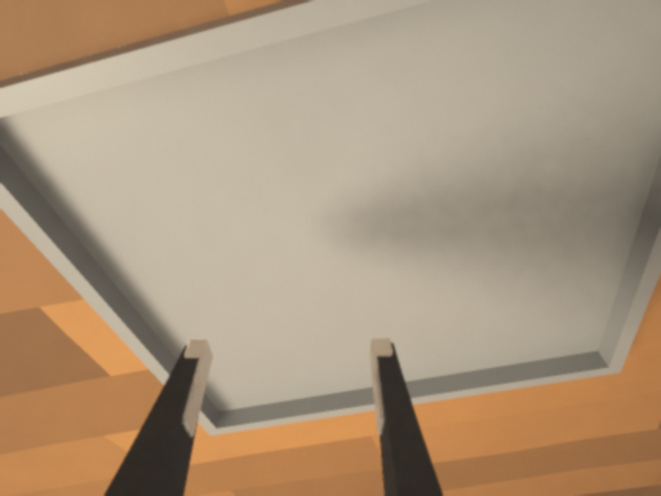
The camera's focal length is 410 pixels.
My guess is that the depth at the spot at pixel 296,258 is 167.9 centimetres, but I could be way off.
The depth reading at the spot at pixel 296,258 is 15.8 centimetres.
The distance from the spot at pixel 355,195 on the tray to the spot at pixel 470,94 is 4.7 centimetres.
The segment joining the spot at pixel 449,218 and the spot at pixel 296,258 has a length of 6 centimetres.
